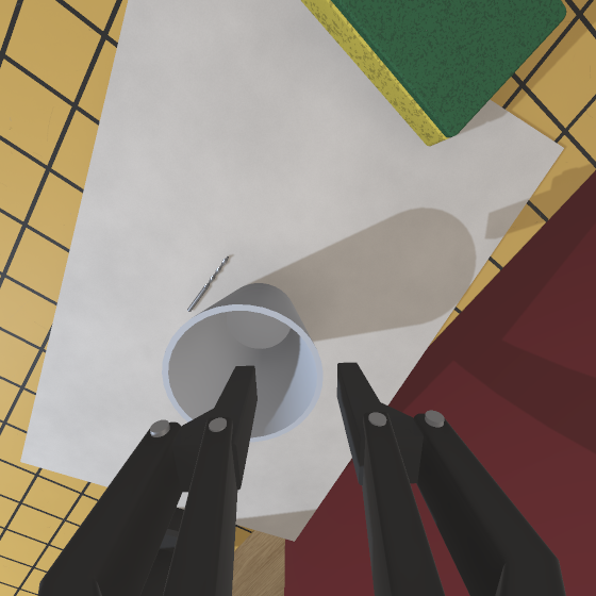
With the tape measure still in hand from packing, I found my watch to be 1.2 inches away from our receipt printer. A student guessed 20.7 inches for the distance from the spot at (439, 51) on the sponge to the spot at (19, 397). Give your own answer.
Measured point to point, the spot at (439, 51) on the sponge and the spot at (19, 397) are 14.9 inches apart.
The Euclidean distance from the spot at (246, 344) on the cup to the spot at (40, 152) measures 7.2 inches.
